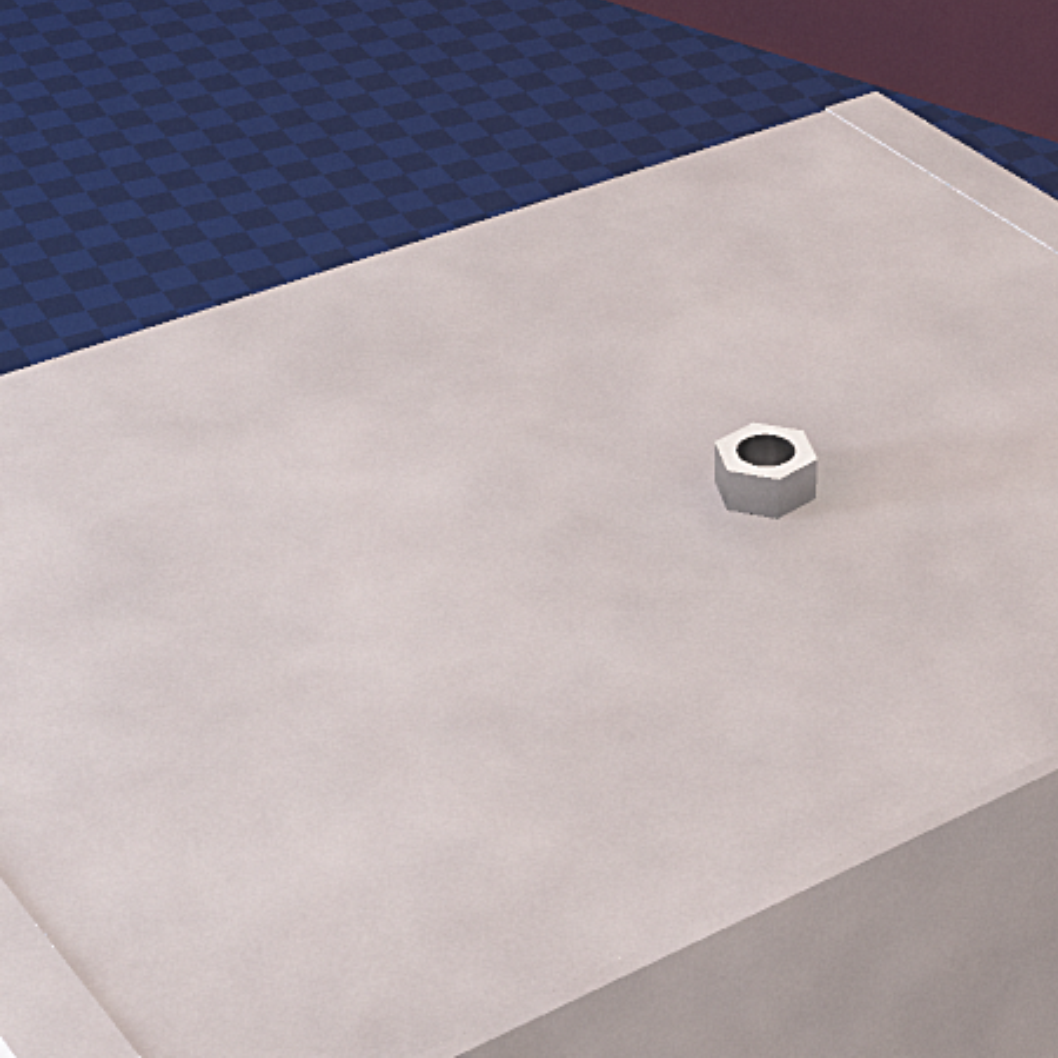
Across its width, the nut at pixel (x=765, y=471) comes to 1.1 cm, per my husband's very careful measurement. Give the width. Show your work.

Actual size = 1.1 cm (given)
Answer: 1.1 cm
